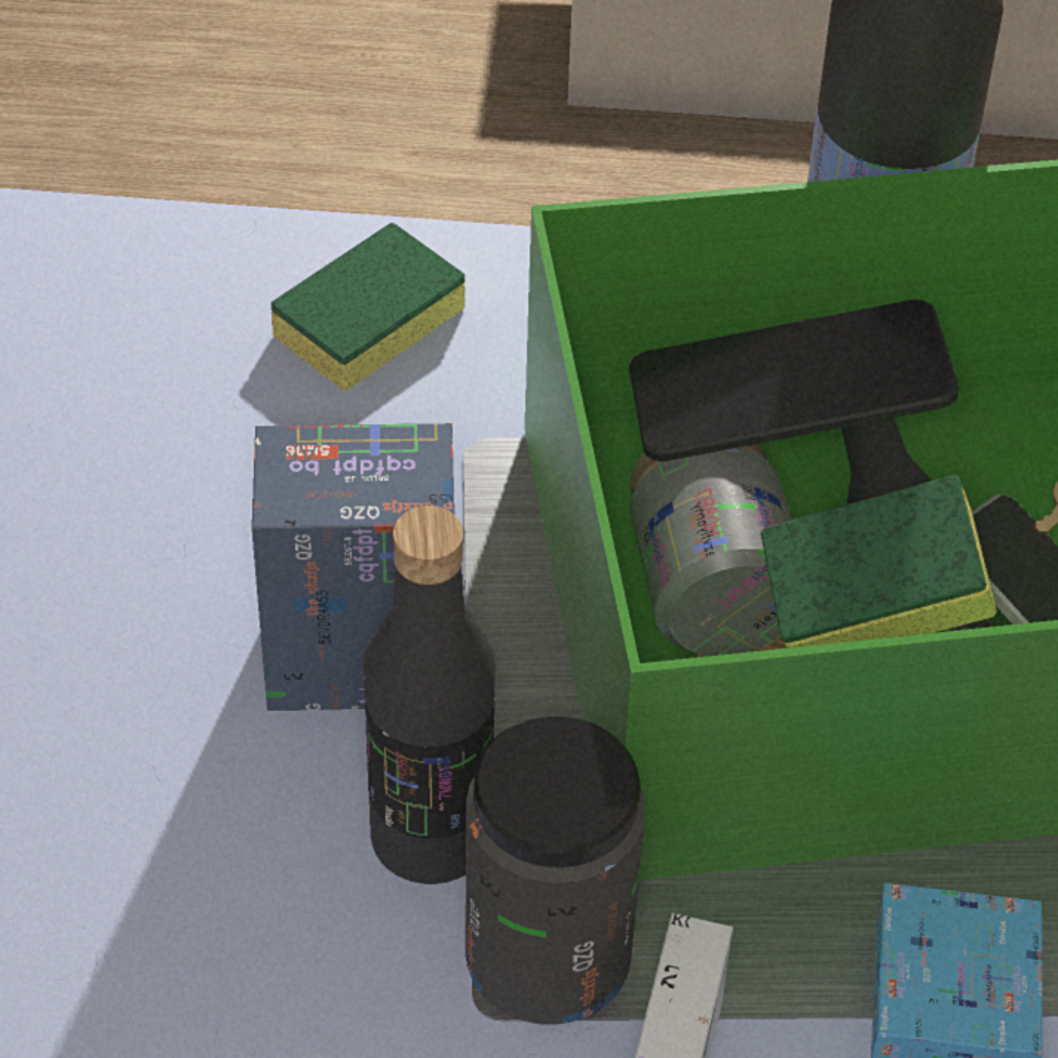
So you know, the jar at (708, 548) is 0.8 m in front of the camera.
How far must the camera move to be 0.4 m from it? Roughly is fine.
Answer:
0.4 m
